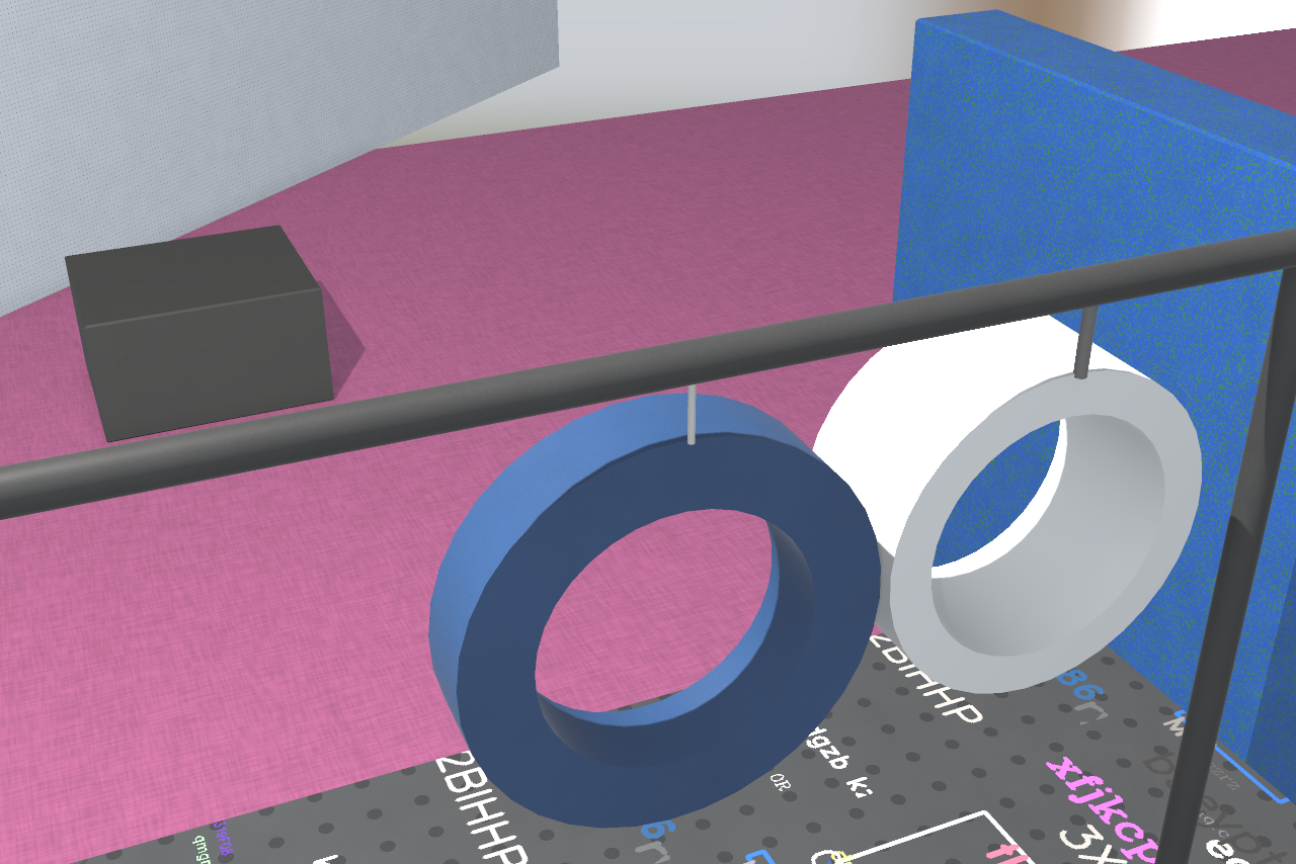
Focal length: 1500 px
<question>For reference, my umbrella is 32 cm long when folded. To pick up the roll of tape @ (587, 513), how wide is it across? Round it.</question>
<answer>About 11 cm</answer>
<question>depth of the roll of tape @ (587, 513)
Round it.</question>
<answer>About 34 cm</answer>
